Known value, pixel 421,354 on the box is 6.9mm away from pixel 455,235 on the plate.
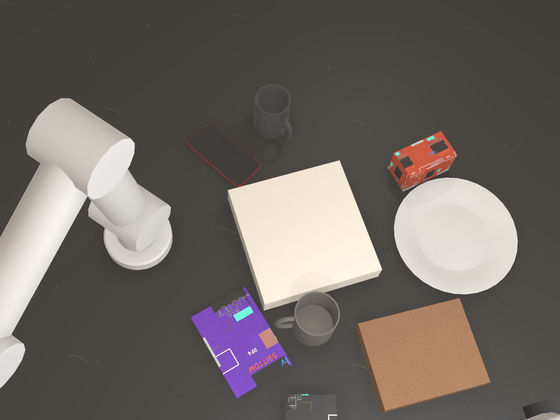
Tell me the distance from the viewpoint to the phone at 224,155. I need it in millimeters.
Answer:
1584mm
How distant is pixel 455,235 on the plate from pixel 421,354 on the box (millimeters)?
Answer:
It looks closer to 283mm, so I'd double-check that 6.9mm.
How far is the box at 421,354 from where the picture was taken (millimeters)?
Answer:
1408mm
